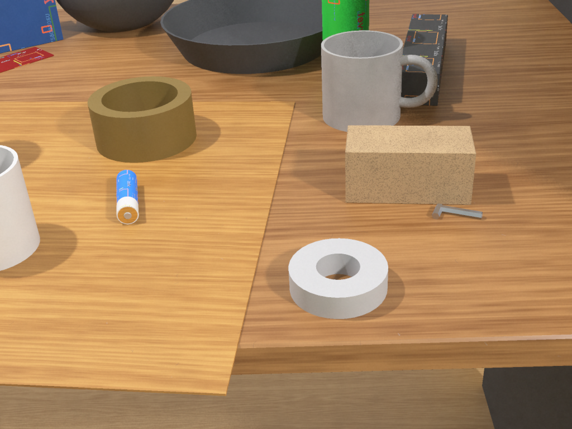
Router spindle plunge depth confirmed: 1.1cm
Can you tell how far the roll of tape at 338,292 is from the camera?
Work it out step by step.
Physical size ≈ 6.9 cm
Edges: (289, 278), (387, 278)
Size in the image = 387 - 289 = 98 px
Focal length ≈ 740 px
Distance = focal length × physical size / size in the image = 740 × 6.9 / 98 = 52.1 cm
